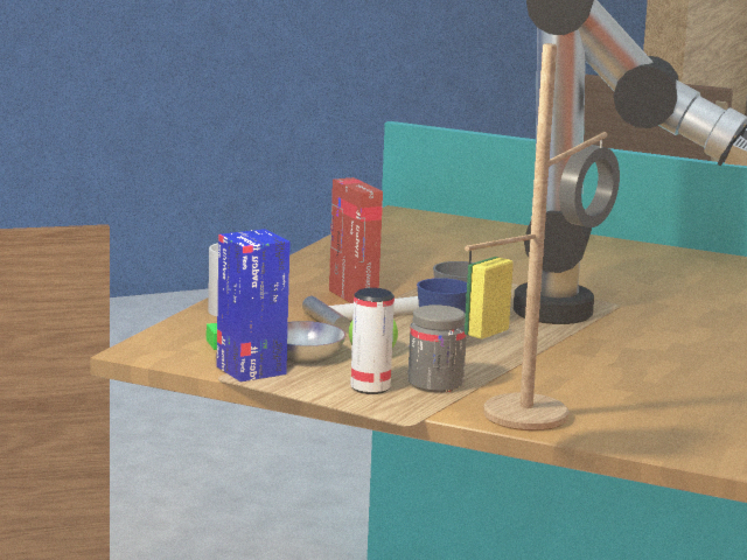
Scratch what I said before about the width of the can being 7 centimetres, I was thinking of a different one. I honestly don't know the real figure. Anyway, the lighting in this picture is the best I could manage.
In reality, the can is 5 centimetres wide.
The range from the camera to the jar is 245 centimetres.
